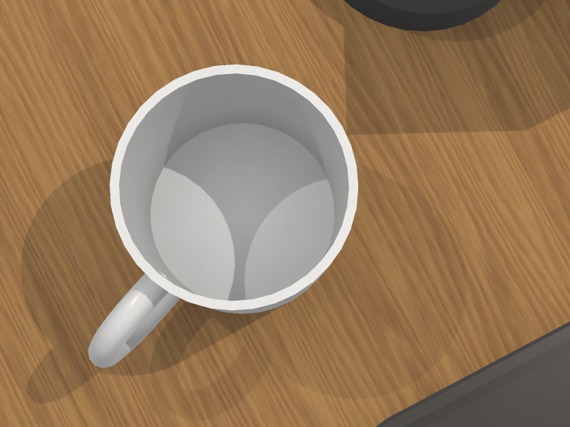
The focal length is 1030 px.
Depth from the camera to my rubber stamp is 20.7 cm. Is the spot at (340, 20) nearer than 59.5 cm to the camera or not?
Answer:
Yep
